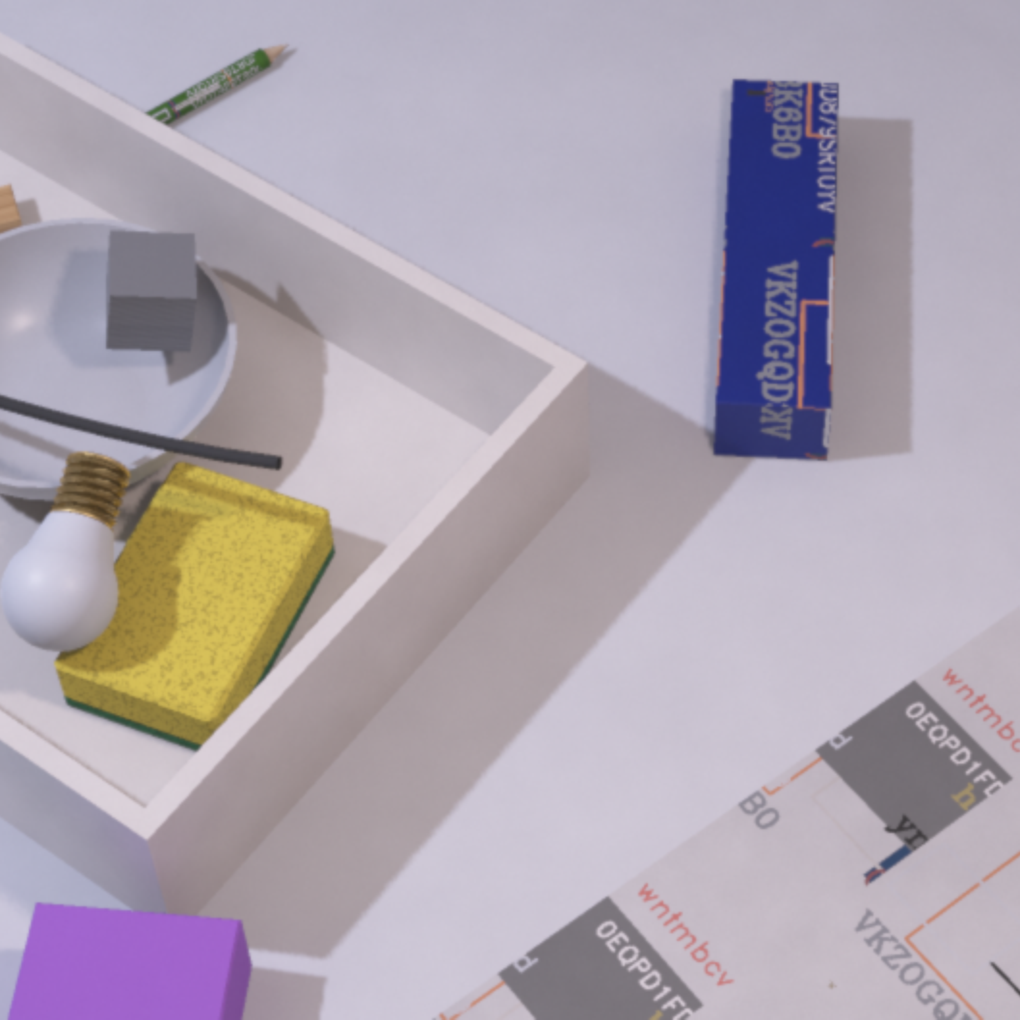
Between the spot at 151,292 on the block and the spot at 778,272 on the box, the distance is 259 mm.
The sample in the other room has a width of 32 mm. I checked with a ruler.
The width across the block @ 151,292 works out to 35 mm.
